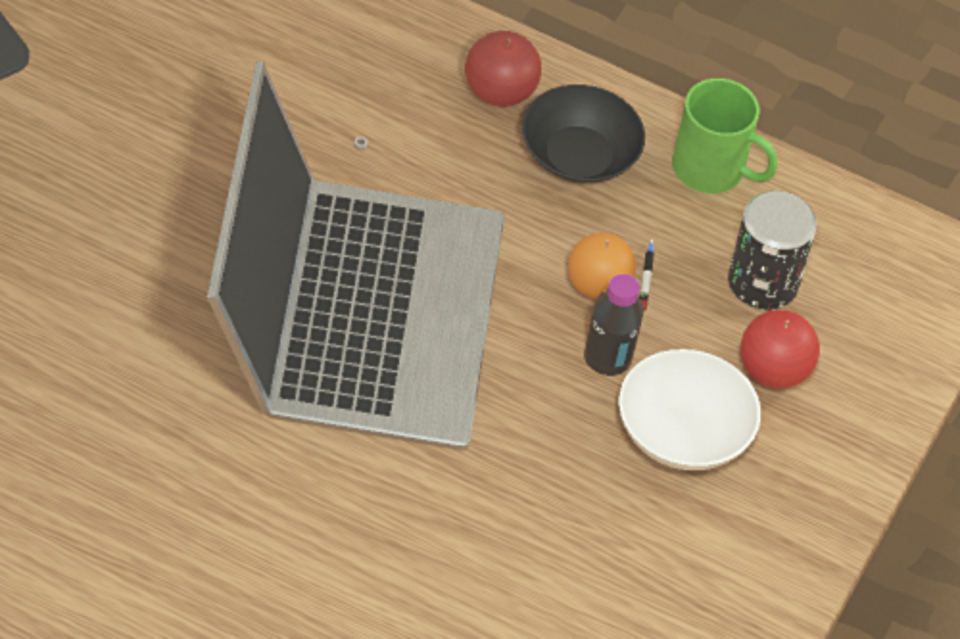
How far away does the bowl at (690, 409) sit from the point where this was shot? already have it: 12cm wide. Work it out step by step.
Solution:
Real size ~ 12.0 cm, as given
Opposite edges: (621, 409), (759, 409)
Apparent size = 759 - 621 = 138 px
Focal length ~ 4230 px
Depth = focal length * real size / apparent size = 4230 * 12.0 / 138 = 367.8 cm
